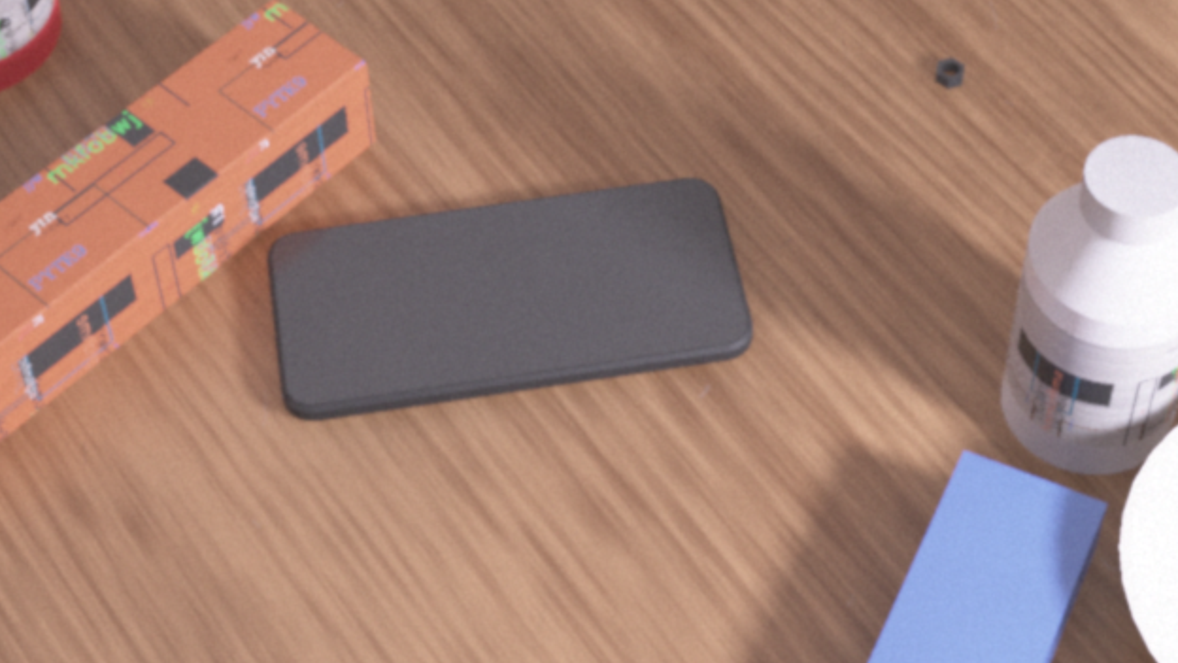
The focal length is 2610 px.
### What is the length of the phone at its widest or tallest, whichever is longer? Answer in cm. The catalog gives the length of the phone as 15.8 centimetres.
15.8

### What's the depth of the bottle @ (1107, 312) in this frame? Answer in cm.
79

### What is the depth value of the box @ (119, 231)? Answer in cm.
86

